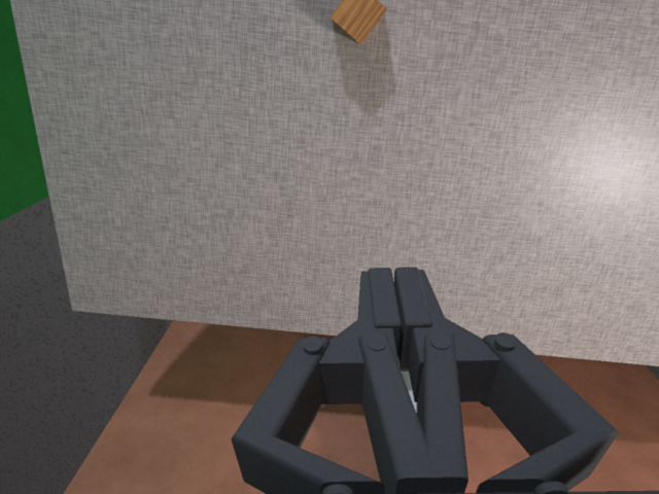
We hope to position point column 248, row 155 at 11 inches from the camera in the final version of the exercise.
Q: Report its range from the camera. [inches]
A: 15.1 inches
